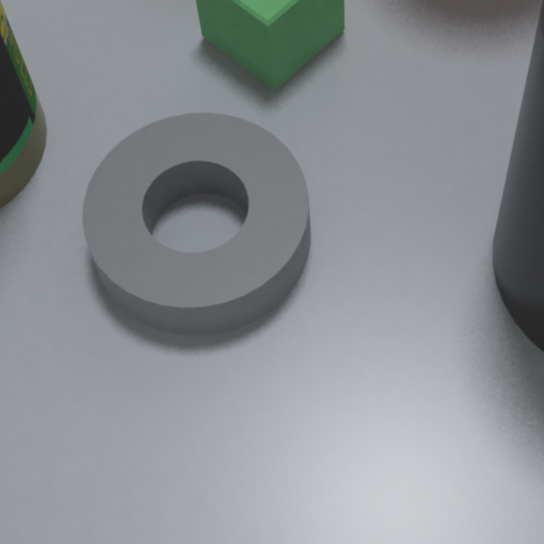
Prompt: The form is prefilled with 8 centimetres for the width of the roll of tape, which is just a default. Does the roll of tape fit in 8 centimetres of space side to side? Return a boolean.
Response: True

